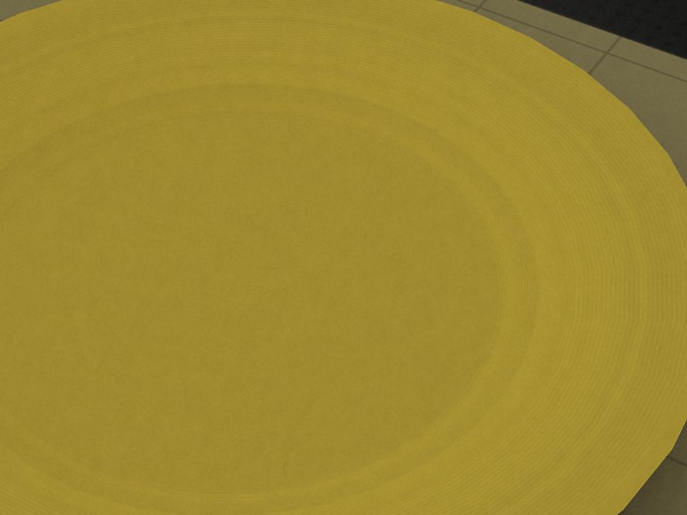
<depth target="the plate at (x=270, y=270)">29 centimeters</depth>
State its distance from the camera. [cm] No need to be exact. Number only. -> 29
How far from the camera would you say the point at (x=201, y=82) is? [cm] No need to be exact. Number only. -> 33
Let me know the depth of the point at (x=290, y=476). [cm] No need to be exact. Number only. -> 25
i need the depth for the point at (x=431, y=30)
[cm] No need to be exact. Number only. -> 33
